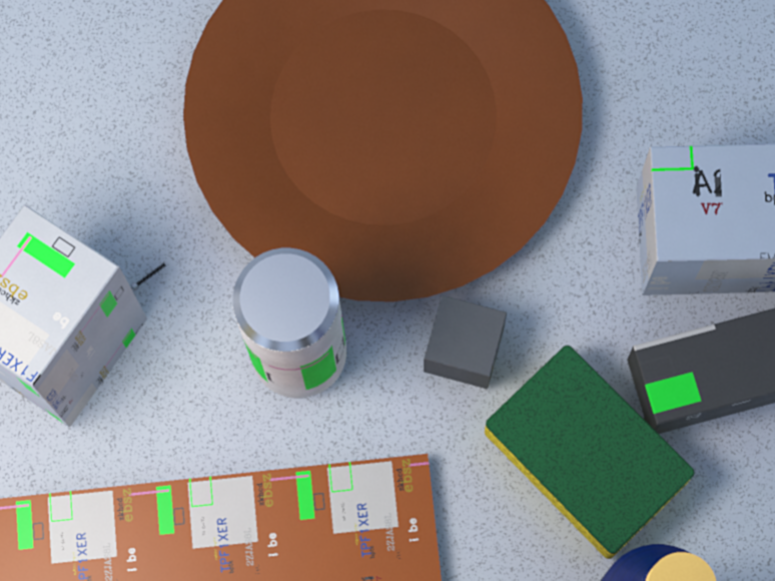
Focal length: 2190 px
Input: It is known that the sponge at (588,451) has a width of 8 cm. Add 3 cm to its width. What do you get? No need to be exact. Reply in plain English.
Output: It works out to 11 cm.
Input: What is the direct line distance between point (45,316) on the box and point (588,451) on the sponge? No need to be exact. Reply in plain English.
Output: Going straight from point (45,316) on the box to point (588,451) on the sponge covers 36 cm.
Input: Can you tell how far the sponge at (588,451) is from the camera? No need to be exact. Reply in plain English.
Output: The sponge at (588,451) is at a depth of 141 cm.
